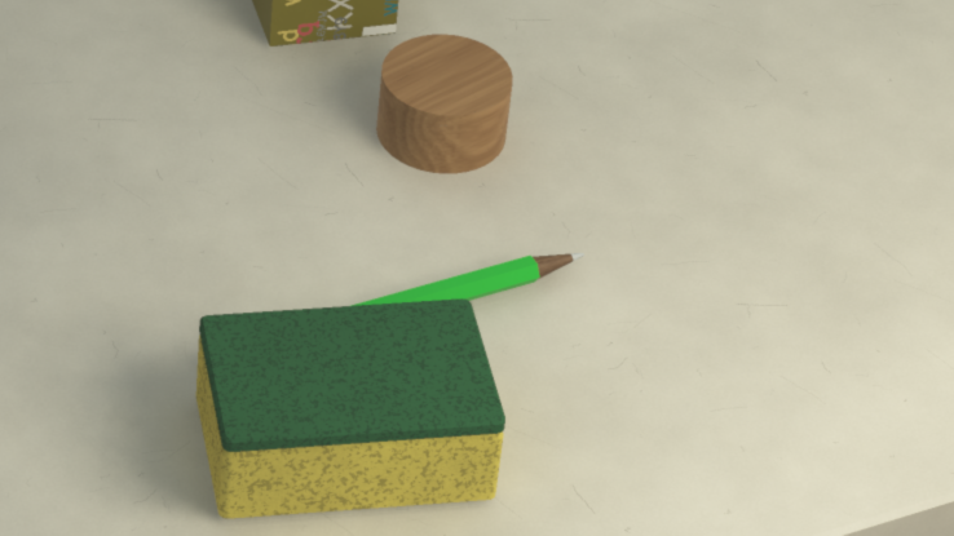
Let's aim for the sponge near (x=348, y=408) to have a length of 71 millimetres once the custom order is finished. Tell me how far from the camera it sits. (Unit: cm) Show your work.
Real size ~ 9.5 cm
Edges: (200, 418), (498, 396)
Apparent size = sqrt((498 - 200)**2 + (418 - 396)**2) = 299 px
Focal length ~ 3200 px
Distance = focal length * real size / apparent size = 3200 * 9.5 / 299 = 101.7 cm
